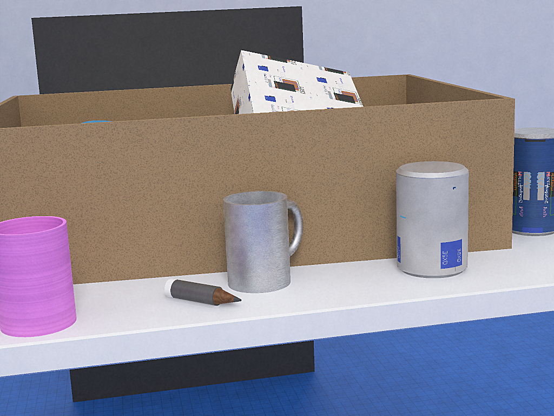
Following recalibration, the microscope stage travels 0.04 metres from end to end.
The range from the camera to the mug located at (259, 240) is 0.82 metres.
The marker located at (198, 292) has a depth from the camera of 0.8 metres.
